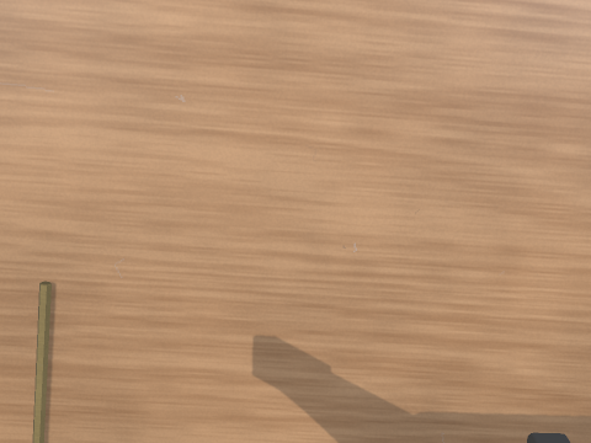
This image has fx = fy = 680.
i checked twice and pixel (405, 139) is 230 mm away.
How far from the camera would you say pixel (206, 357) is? 253 mm
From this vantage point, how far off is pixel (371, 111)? 228 mm
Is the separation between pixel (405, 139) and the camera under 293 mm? yes
